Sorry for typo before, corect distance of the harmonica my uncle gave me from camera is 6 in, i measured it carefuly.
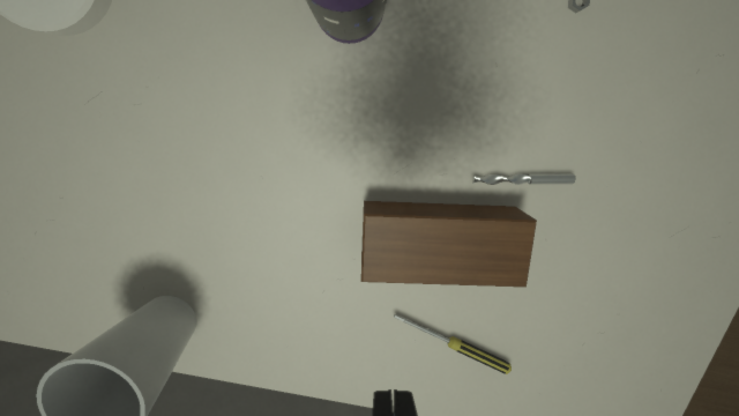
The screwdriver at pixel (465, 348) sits 14 in from the camera.
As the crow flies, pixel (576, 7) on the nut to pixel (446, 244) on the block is 8 in.
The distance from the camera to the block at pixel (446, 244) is 11 in.
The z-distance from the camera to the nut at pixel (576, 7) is 11 in.
